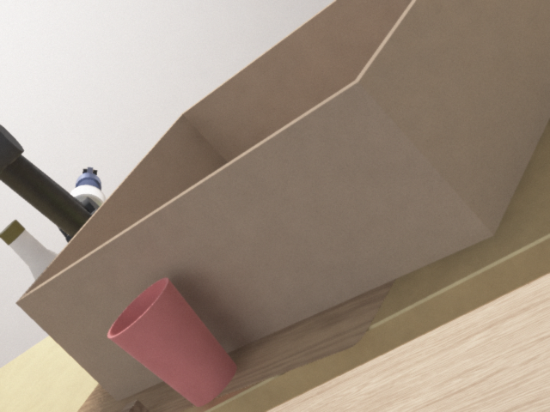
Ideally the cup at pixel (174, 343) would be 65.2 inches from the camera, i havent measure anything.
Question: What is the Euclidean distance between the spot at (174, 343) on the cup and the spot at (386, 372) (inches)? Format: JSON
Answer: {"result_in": 82.4}

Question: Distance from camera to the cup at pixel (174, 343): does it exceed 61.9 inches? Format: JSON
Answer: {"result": false}

